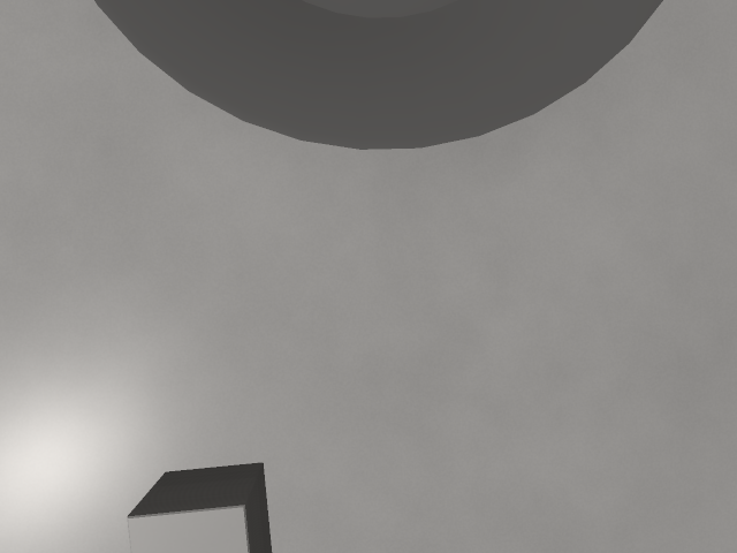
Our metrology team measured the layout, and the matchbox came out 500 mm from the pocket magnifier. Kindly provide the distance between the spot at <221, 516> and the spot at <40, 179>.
117 mm.
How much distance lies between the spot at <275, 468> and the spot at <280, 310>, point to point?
52 mm.
